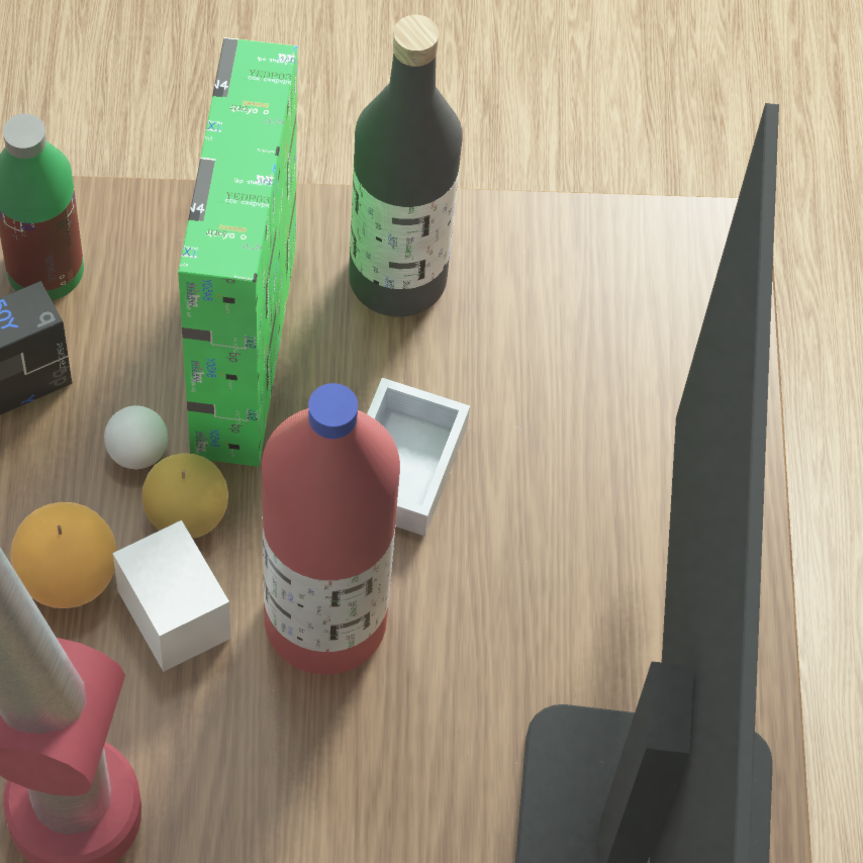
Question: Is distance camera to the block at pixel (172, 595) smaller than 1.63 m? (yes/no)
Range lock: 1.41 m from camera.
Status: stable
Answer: yes

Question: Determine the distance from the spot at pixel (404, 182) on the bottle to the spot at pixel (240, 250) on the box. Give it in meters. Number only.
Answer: 0.14

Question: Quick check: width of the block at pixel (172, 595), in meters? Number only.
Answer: 0.05

